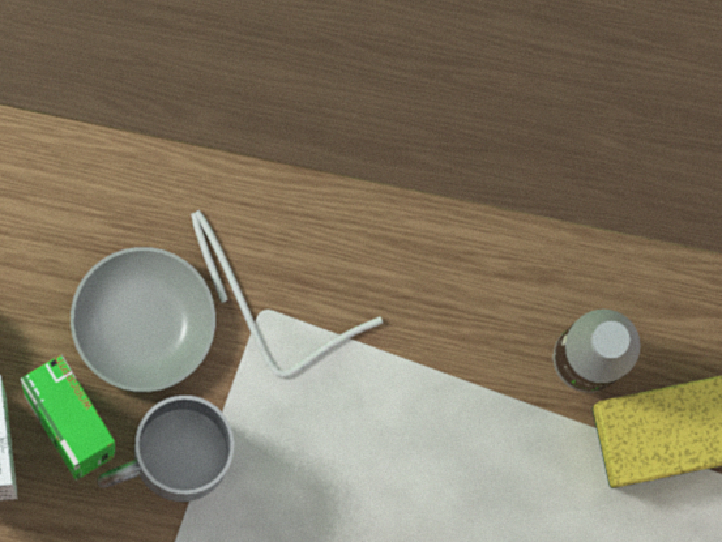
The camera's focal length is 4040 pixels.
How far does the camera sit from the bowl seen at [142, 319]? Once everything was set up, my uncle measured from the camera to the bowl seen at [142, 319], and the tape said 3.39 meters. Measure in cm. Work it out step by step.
Depth = 339.0 cm (as stated)
There's nothing to calculate: the depth is 339.0 cm.
